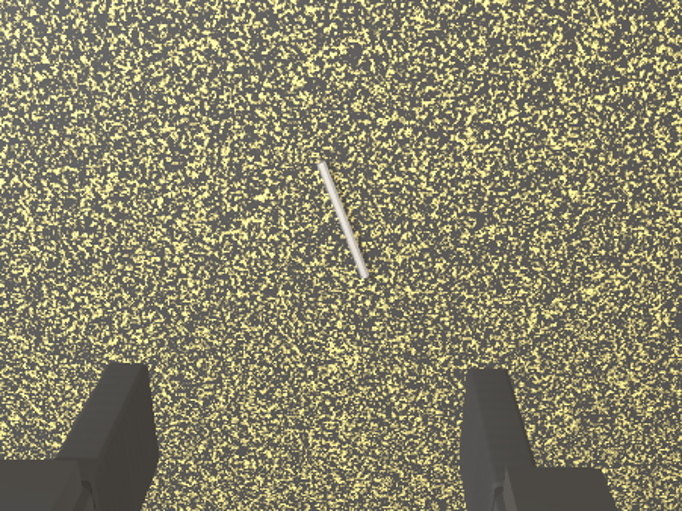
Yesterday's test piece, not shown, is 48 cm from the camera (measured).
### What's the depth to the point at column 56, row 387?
Roughly 32.2 cm.

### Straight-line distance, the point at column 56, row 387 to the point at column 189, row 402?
Straight line: 5.6 cm.

